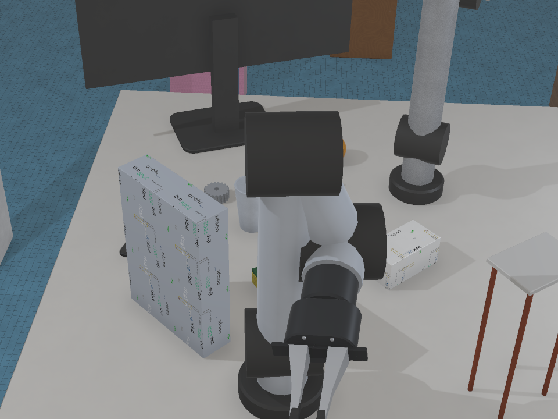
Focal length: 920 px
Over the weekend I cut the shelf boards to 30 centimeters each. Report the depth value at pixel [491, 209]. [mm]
1847 mm
